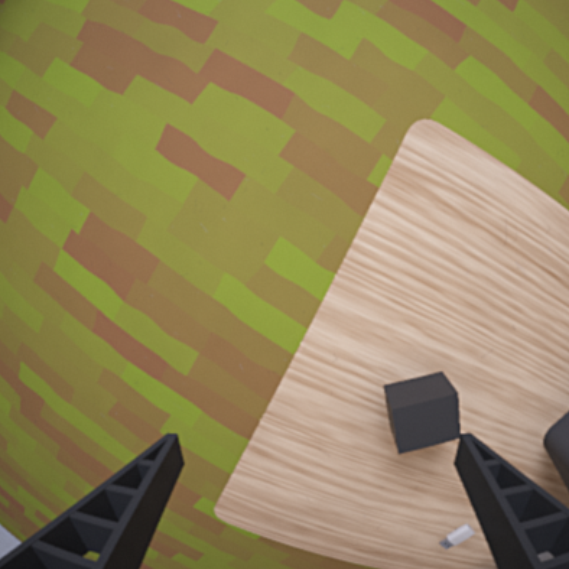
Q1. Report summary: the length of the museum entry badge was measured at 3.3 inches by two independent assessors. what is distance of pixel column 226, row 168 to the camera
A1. 8.6 inches

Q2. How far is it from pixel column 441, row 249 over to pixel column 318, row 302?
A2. 3.3 inches

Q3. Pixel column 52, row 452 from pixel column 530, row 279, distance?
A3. 16.7 inches

